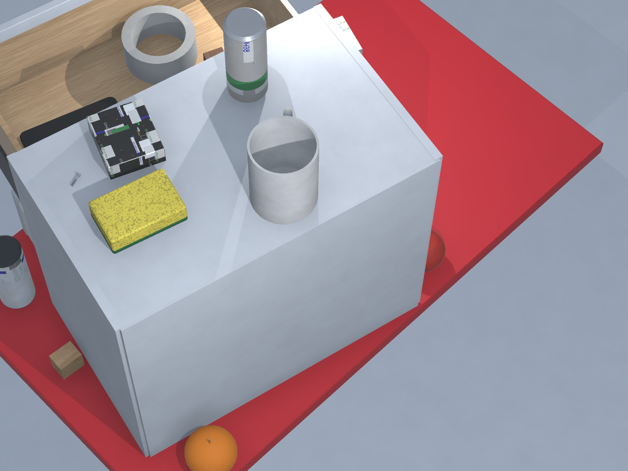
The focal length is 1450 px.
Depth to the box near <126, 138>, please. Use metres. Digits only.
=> 1.8
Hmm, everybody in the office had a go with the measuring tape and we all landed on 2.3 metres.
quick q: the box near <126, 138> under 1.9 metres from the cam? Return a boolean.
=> false
